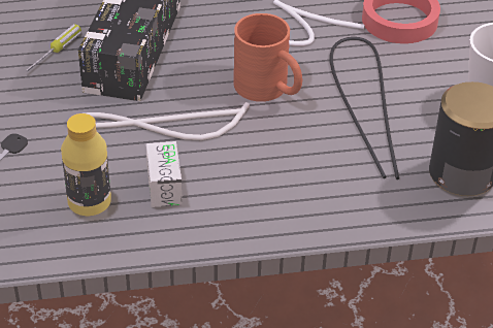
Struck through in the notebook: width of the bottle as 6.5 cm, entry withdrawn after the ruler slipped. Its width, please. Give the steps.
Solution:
Distance from the camera ≈ 118.3 cm
Opposite edges: (63, 166), (107, 162)
Size in the image = √((107 − 63)² + (166 − 162)²) = 44 px
Focal length ≈ 1110 px
True size = distance from the camera × size in the image ÷ focal length = 118.3 × 44 ÷ 1110 = 4.7 cm
